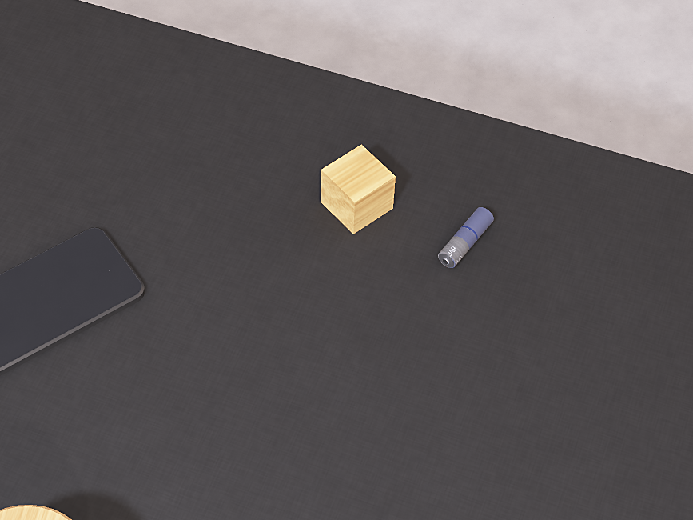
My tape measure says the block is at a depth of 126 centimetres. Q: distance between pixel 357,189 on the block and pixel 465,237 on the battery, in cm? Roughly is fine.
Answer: approximately 9 centimetres
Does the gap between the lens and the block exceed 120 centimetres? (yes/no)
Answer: yes
